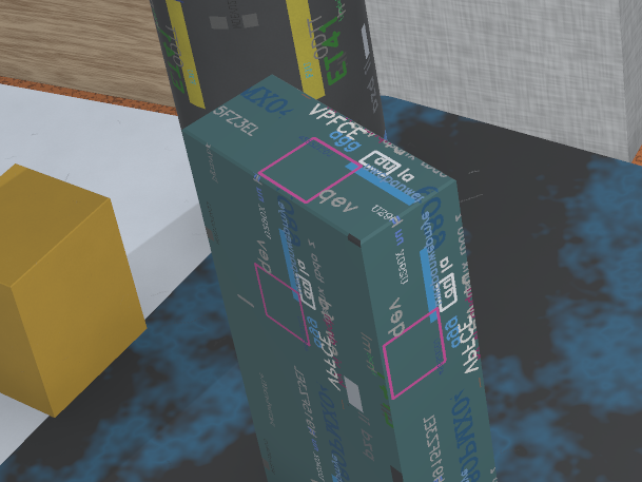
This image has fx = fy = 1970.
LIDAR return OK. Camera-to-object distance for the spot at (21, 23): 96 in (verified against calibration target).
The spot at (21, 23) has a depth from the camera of 96 in.
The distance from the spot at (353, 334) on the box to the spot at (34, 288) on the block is 7.3 in.
